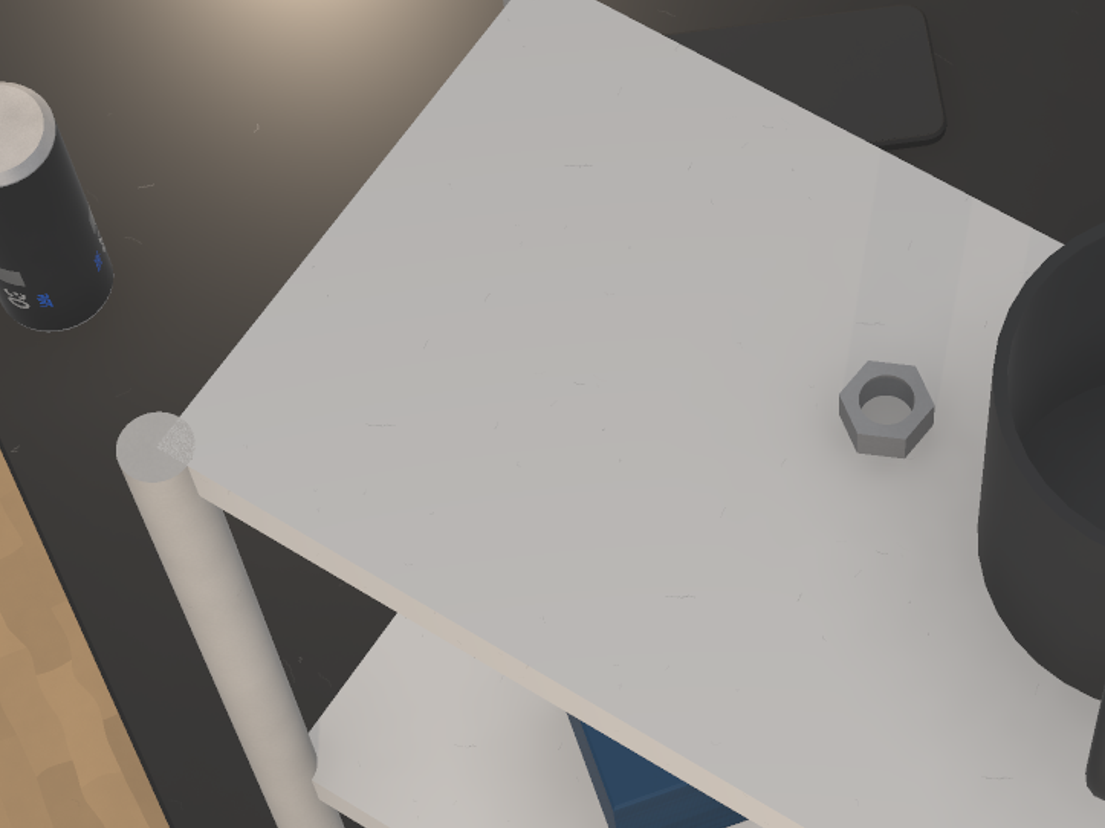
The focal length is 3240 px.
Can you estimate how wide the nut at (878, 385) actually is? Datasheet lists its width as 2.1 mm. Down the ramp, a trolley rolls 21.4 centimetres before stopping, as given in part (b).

I think there's been a mix-up: it looks like 2.1 centimetres, not 2.1 mm.

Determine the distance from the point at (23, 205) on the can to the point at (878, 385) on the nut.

72.5 centimetres.

